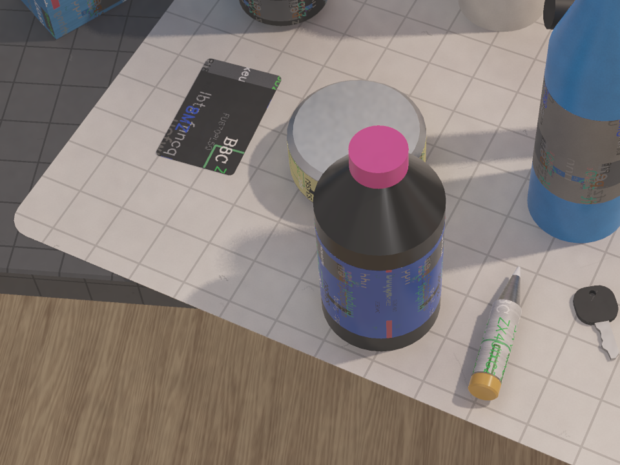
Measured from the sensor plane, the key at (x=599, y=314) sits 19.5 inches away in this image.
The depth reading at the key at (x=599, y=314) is 19.5 inches.
